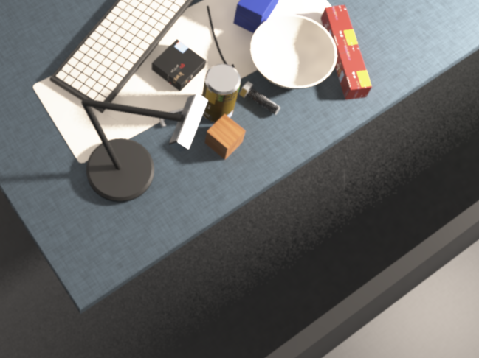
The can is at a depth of 1.45 meters.
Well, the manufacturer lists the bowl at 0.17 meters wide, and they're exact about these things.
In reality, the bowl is 0.17 meters wide.
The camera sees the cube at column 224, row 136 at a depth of 1.5 meters.
